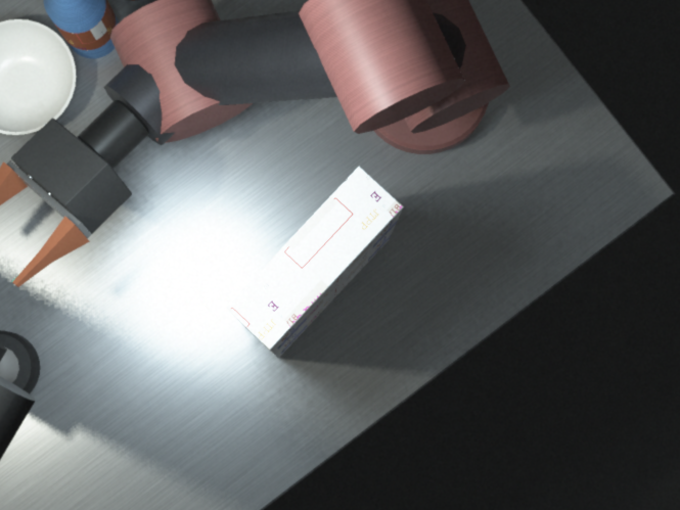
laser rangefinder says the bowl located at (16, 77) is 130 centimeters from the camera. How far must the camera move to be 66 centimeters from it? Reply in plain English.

That would be 64 centimeters.

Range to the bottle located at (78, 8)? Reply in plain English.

The bottle located at (78, 8) sits 117 centimeters from the camera.

